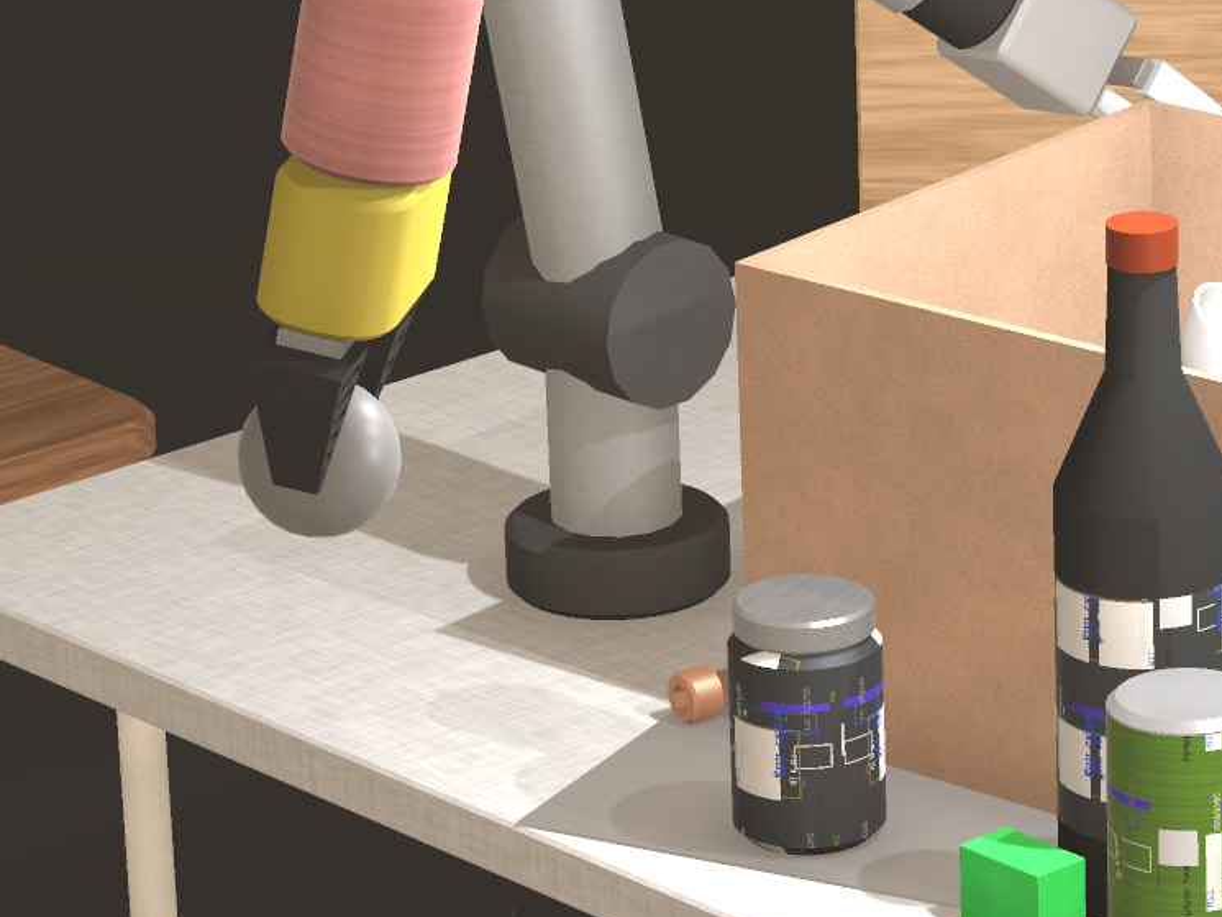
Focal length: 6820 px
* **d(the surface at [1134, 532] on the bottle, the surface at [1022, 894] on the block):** 0.16 m
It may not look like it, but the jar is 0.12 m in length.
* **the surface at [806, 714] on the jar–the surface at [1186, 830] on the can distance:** 0.22 m
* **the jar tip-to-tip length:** 0.12 m
